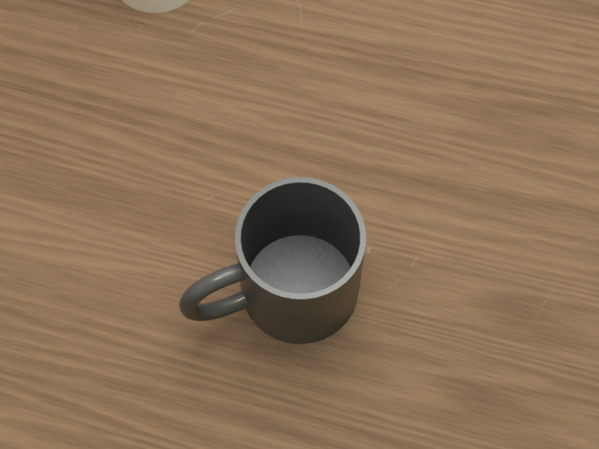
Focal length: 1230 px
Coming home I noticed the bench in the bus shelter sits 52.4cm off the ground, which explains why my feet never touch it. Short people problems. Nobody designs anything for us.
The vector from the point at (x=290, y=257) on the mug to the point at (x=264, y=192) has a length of 7.8cm.
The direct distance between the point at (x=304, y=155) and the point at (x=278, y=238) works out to 5.8cm.
